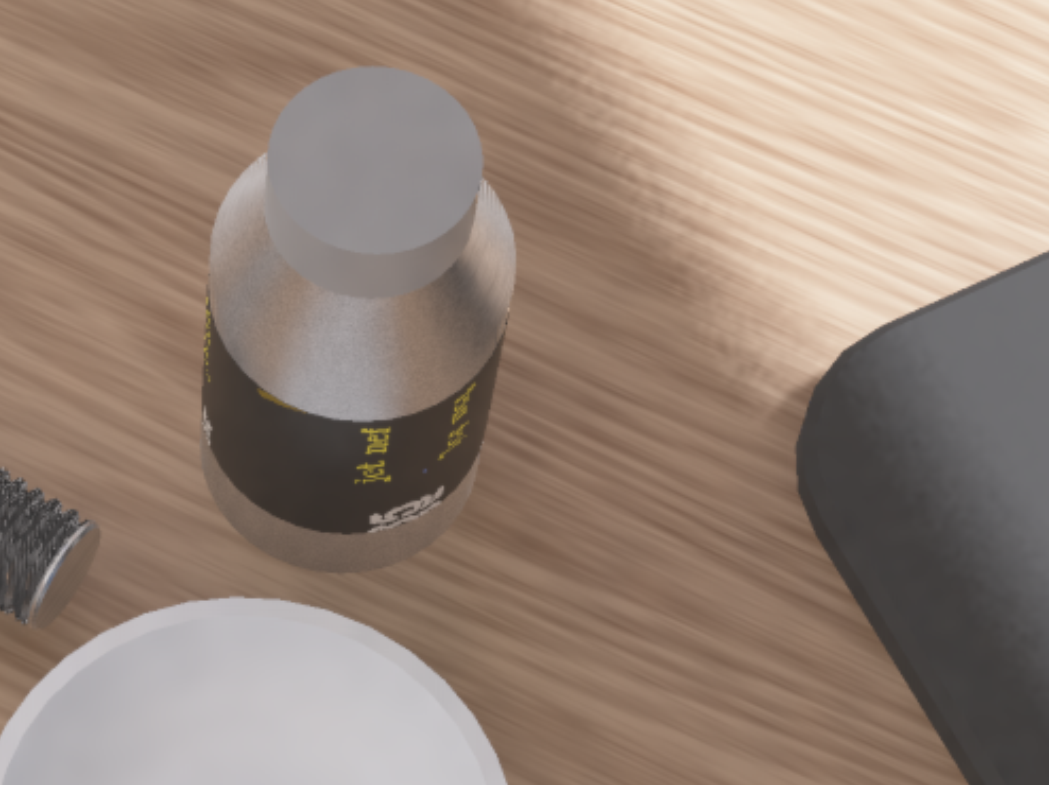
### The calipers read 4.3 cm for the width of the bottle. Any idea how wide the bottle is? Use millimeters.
43

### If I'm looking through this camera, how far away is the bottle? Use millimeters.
573

